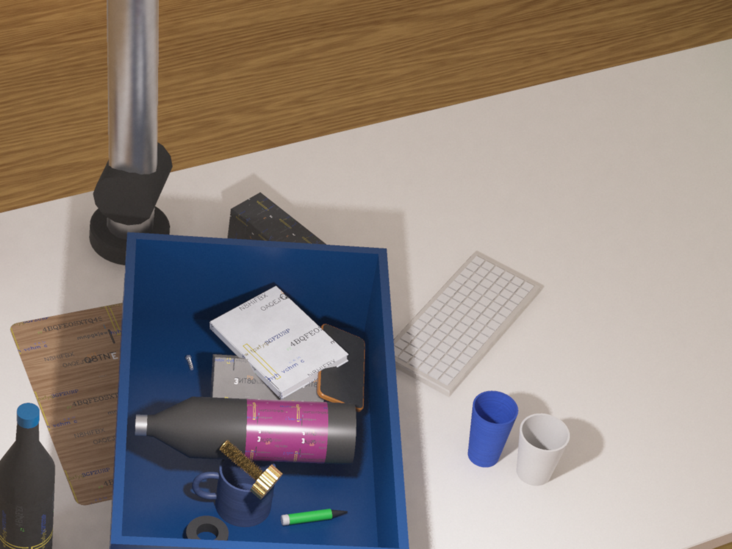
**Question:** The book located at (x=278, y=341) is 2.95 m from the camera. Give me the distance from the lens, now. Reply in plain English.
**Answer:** The depth is 2.95 m.

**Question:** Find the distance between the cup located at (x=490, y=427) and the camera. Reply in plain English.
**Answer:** Depth: 2.91 m.

